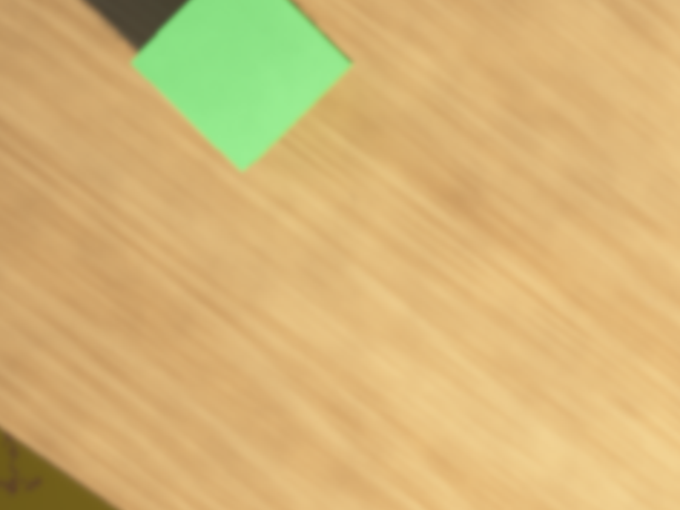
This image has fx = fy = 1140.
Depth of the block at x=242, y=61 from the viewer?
The scene depth at the block at x=242, y=61 is 15.1 inches.
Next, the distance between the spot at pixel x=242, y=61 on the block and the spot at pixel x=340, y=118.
The direct distance between the spot at pixel x=242, y=61 on the block and the spot at pixel x=340, y=118 works out to 2.5 inches.
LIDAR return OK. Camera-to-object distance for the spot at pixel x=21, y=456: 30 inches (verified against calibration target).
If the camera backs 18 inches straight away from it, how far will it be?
That would be 48 inches.
